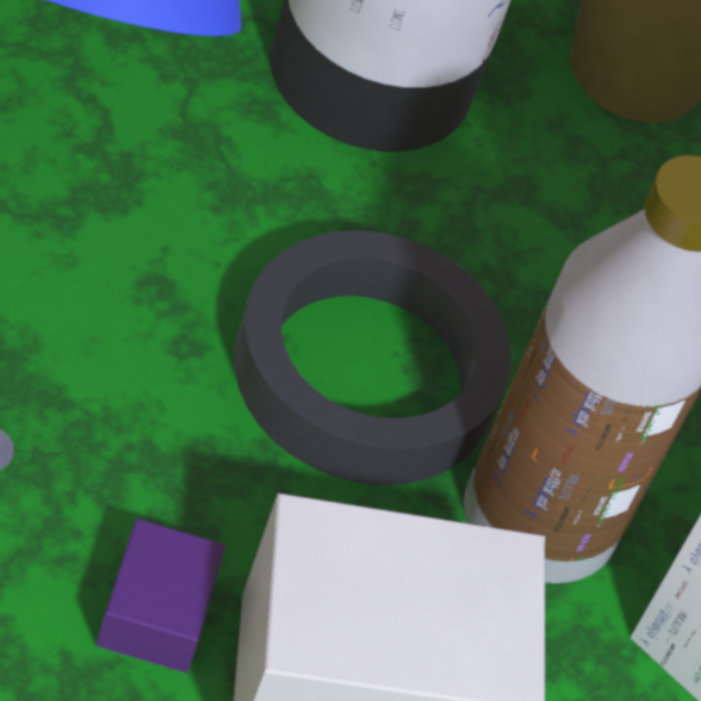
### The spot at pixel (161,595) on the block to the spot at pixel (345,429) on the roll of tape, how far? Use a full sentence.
The distance from the spot at pixel (161,595) on the block to the spot at pixel (345,429) on the roll of tape is 0.104 m.

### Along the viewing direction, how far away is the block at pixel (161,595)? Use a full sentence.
Measured from the camera, the block at pixel (161,595) is 0.944 m away.

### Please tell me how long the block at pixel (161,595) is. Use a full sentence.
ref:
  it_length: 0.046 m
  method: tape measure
Along its longest axis, the block at pixel (161,595) measures 0.046 m.

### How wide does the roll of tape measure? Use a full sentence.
The roll of tape has a width of 0.1 m.

